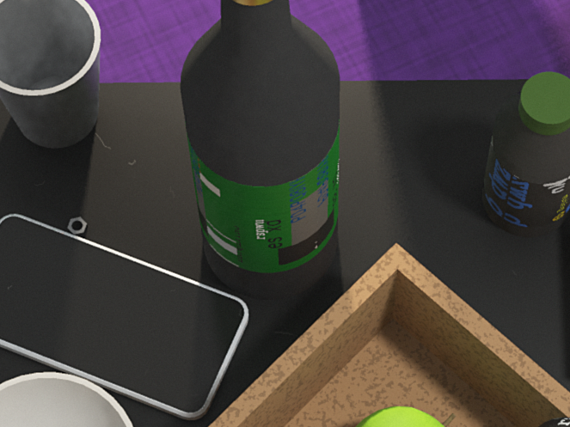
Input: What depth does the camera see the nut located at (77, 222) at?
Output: 107.8 cm
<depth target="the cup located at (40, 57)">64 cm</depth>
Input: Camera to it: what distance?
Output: 64 cm
